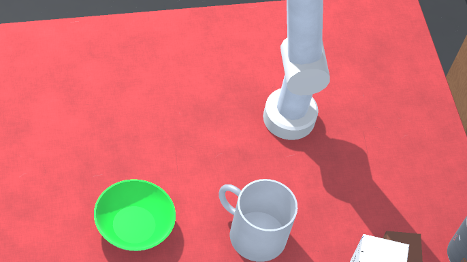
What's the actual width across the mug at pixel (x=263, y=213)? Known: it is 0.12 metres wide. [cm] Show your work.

Real span = 12.0 cm, as given
There's nothing to calculate: the width is 12.0 cm.
